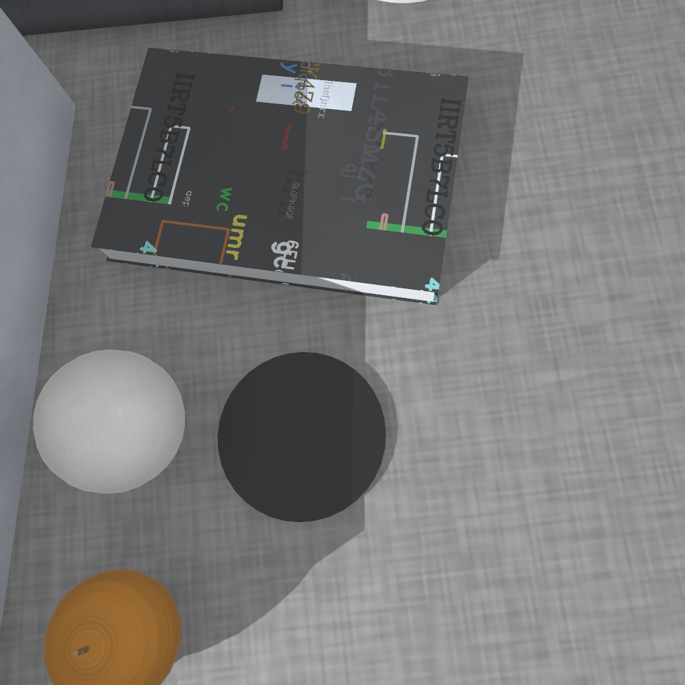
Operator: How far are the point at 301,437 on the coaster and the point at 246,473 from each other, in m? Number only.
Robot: 0.036
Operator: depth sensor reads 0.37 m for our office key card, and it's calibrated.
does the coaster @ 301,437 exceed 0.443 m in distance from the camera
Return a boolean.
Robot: False
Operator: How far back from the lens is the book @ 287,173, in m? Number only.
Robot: 0.379
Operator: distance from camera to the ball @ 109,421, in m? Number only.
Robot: 0.298
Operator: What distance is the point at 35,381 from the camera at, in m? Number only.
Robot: 0.38
